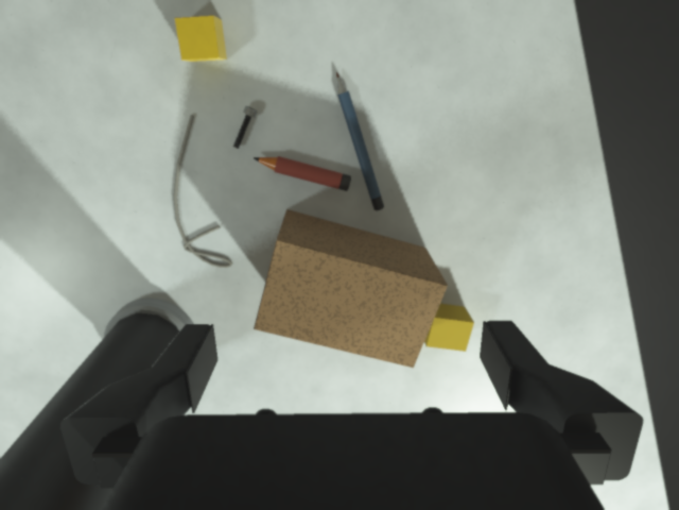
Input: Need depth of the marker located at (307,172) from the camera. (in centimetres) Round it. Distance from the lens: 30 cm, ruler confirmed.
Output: The camera is 30 cm from the marker located at (307,172).
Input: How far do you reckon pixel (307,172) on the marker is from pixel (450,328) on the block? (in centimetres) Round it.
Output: I get 15 cm.
